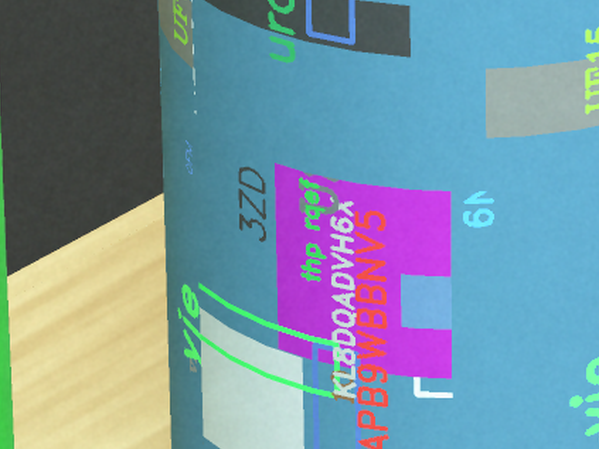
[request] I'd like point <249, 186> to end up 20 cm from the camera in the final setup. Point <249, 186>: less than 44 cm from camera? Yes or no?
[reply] No
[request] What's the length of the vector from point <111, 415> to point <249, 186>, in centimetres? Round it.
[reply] From point <111, 415> to point <249, 186> it is 9 cm.
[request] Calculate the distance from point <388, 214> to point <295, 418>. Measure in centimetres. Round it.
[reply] A string stretched from point <388, 214> to point <295, 418> would measure 3 cm.
